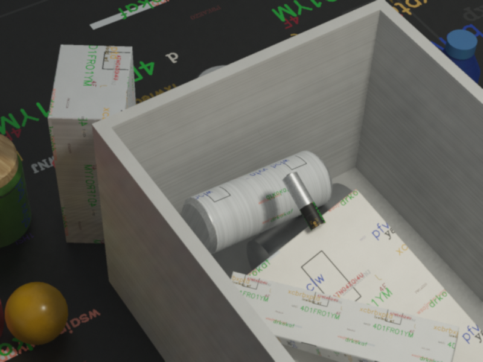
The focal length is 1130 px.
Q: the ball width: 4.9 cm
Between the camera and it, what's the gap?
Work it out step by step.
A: True size ≈ 4.9 cm (from the question)
Endpoints: (14, 335), (58, 290)
Apparent size = √((58 − 14)² + (335 − 290)²) = 63 px
Depth = focal length × true size / apparent size = 1130 × 4.9 / 63 = 87.9 cm
